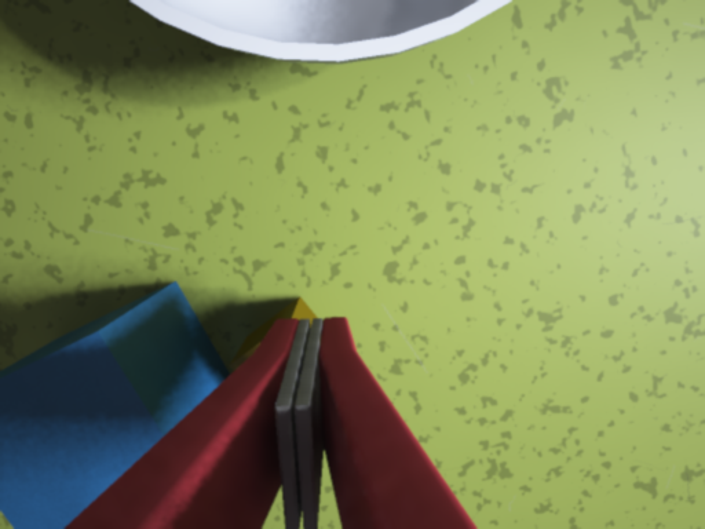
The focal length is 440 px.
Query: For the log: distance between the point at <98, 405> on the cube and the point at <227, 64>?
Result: Roughly 0.1 m.
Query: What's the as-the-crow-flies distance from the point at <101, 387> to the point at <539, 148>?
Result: Roughly 0.14 m.
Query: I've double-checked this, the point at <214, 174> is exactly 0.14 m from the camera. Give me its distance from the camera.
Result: 0.14 m.
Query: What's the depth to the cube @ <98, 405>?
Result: Roughly 0.1 m.
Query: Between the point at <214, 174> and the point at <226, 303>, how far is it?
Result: Roughly 0.04 m.
